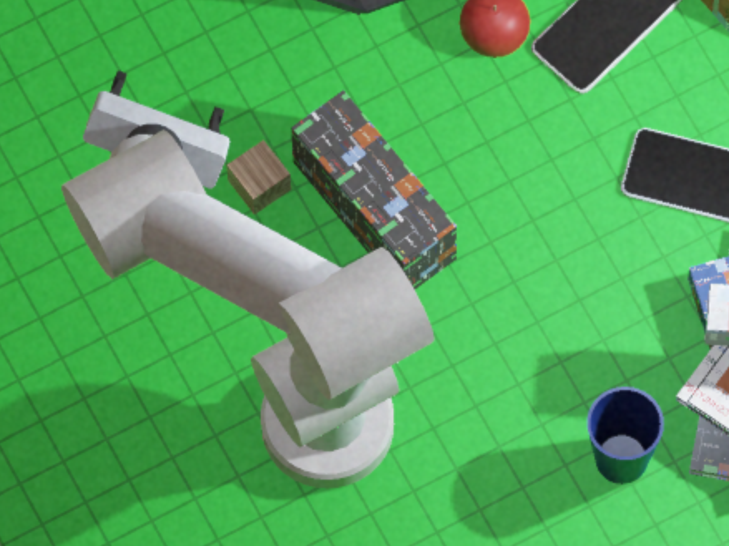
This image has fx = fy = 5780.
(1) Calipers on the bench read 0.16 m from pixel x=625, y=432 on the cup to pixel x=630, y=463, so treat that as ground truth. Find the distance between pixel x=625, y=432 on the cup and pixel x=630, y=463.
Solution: 0.16 m
